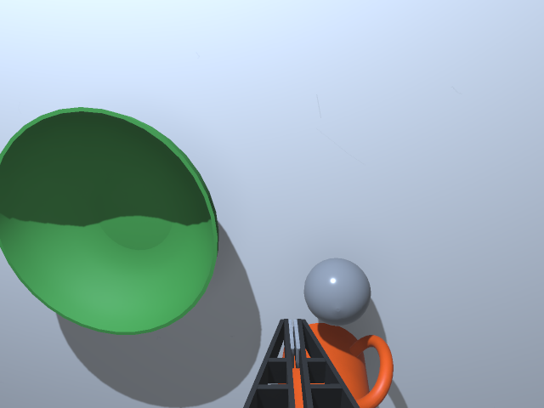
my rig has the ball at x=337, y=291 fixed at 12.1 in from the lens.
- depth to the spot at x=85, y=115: 12 in
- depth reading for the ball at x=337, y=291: 12.1 in
